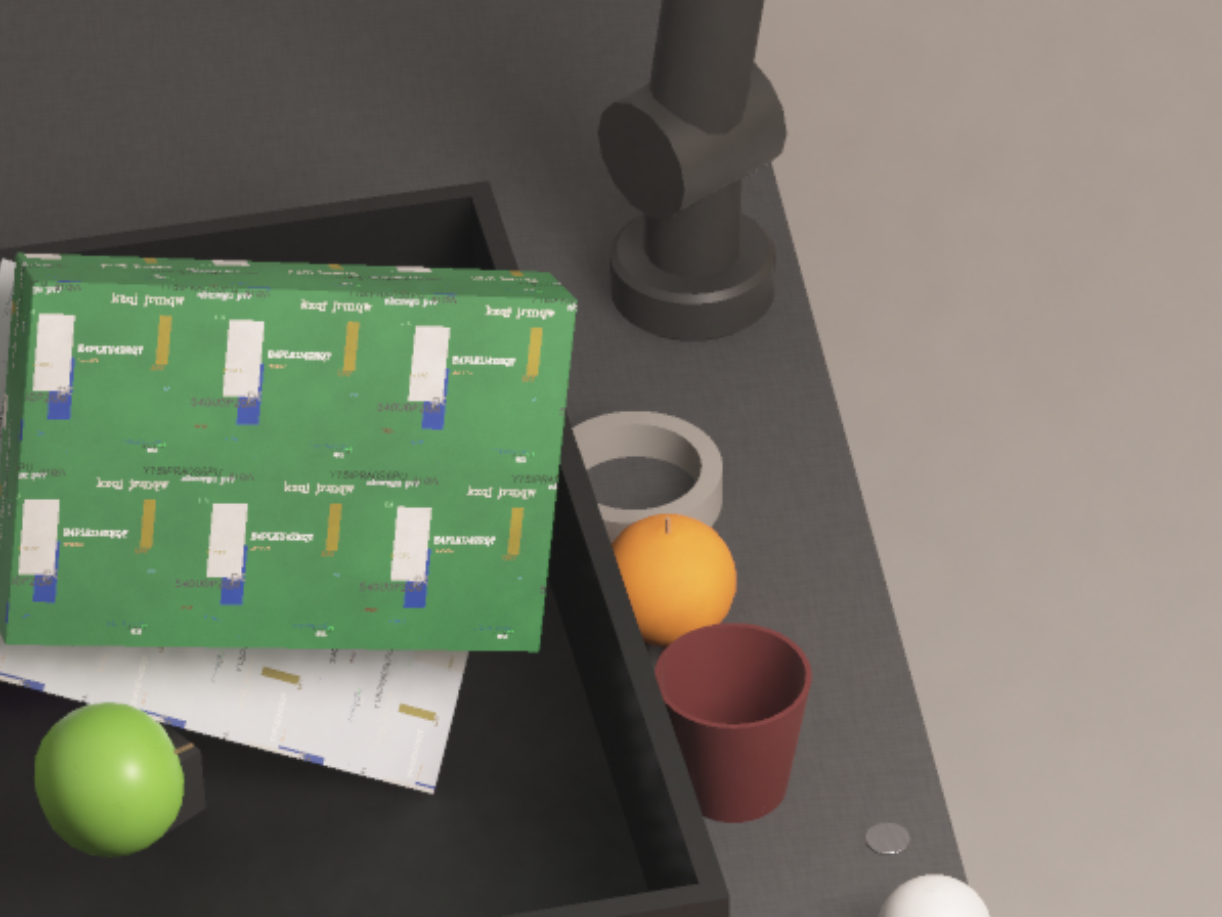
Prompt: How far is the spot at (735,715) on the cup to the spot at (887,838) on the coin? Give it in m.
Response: Roughly 0.1 m in a straight line.

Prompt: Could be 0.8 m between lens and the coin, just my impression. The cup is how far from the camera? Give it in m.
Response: Depth: 2.7 m.

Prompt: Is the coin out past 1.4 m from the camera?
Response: Yes

